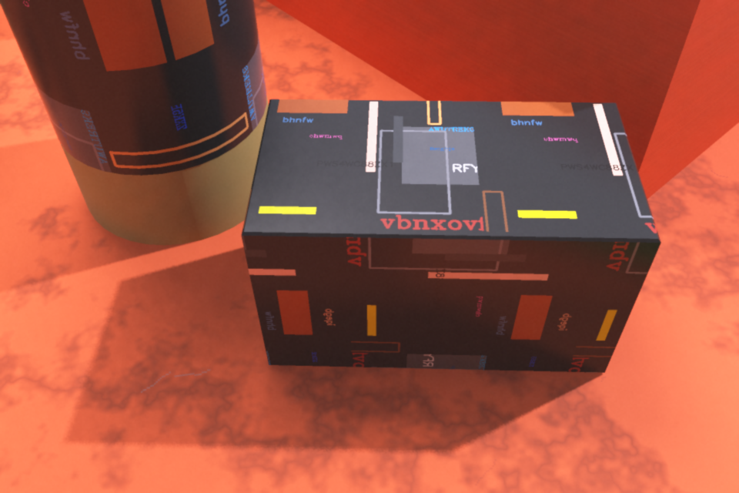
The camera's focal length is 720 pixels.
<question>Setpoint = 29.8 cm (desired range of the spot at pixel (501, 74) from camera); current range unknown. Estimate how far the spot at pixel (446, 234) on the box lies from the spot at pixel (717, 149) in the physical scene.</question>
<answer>About 20 cm apart.</answer>
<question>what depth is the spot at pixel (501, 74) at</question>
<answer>Maybe 31.9 cm.</answer>
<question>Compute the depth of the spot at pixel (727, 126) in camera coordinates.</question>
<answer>Looks like 34.5 cm.</answer>
